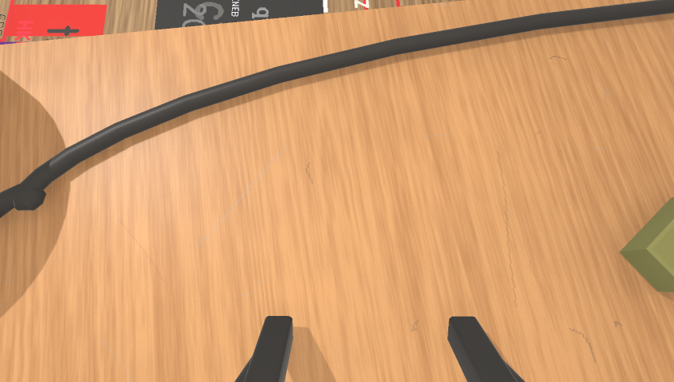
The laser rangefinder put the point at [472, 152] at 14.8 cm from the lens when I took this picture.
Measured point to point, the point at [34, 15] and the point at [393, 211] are 17.1 cm apart.
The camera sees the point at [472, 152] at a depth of 14.8 cm.
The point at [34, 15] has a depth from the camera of 15.3 cm.
